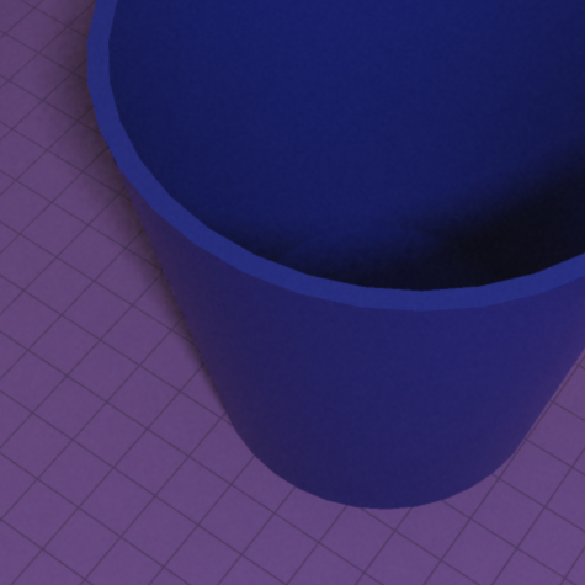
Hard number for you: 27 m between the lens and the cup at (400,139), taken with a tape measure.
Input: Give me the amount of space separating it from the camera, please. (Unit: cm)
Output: I think there's been a mix-up: it looks like 27.4 centimetres, not 27 m.
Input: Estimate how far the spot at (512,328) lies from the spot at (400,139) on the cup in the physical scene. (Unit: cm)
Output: Roughly 9 centimetres.
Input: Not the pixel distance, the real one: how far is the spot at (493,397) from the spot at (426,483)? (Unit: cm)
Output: Roughly 3.9 centimetres.
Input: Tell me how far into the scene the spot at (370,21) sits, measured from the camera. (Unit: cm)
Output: Roughly 25.3 centimetres.
